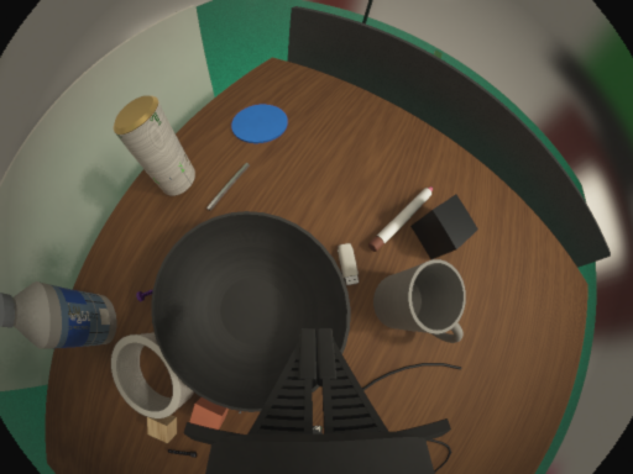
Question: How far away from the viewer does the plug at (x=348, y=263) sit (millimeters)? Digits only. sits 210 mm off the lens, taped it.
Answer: 210

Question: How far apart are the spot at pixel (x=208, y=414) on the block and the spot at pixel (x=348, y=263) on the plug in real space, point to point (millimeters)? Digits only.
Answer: 185

